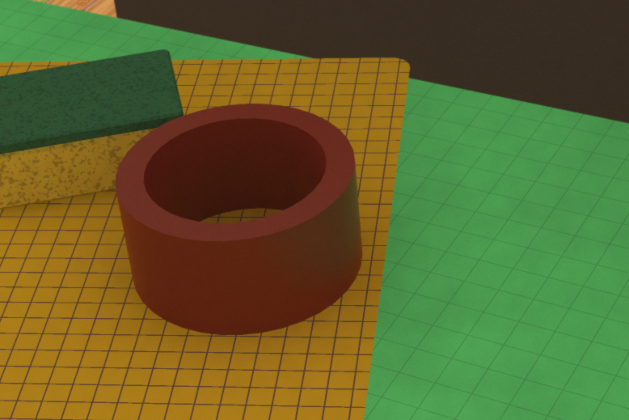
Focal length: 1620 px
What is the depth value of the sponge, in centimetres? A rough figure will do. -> 73 centimeters
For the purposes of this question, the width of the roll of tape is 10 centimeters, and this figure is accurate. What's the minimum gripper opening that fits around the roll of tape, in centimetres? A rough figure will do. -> 10 centimeters
